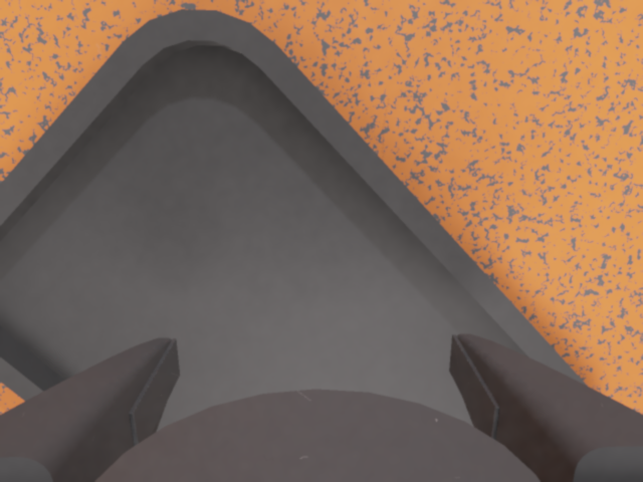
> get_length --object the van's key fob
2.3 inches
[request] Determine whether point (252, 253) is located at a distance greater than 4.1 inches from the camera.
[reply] Yes
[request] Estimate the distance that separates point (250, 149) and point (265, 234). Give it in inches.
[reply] About 1 inch.
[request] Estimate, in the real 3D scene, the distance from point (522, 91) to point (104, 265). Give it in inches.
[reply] ~5.4 inches
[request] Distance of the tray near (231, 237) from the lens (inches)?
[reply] That's 5.7 inches.
